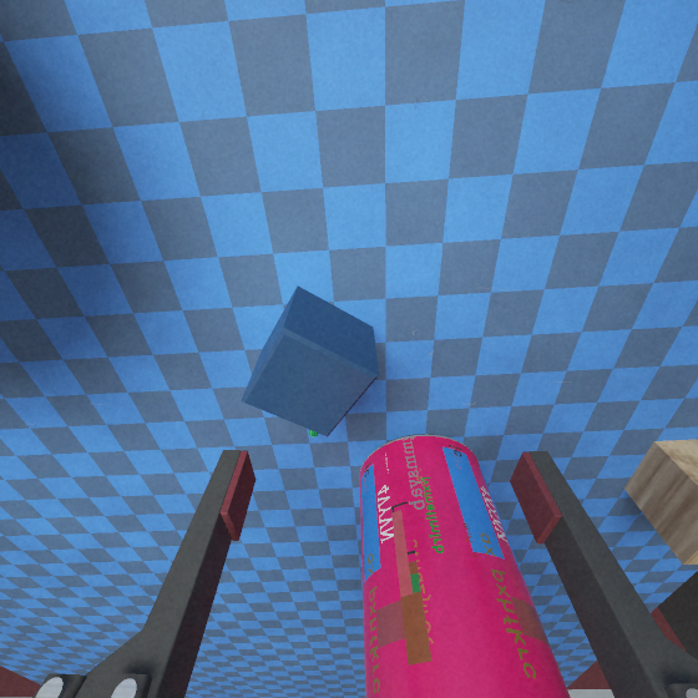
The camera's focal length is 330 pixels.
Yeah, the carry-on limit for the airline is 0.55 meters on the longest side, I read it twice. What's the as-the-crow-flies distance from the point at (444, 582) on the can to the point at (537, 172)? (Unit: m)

approximately 0.139 meters

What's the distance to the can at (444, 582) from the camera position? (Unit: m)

approximately 0.111 meters

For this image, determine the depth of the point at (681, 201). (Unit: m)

approximately 0.109 meters

